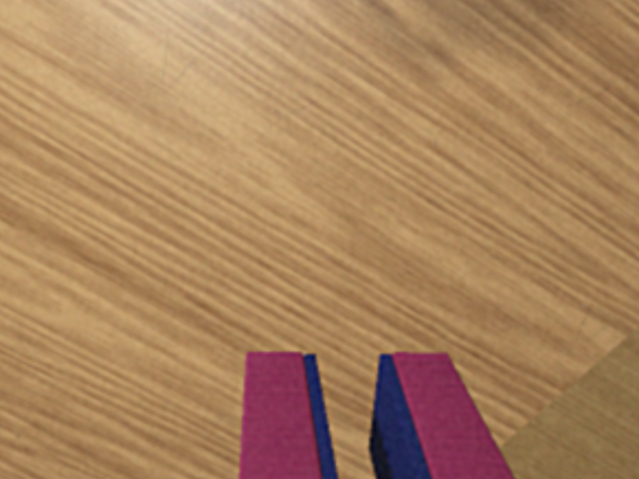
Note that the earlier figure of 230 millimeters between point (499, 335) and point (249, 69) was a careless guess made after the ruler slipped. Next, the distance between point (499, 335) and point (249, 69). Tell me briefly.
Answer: approx 216 millimeters
